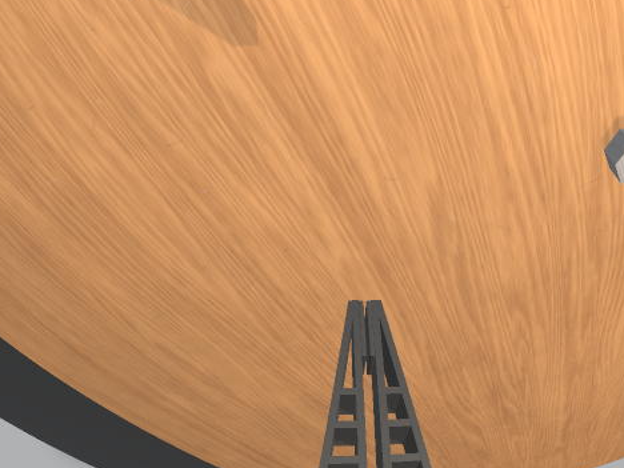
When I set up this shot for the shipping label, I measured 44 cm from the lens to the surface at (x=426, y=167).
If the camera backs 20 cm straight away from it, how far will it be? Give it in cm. 64
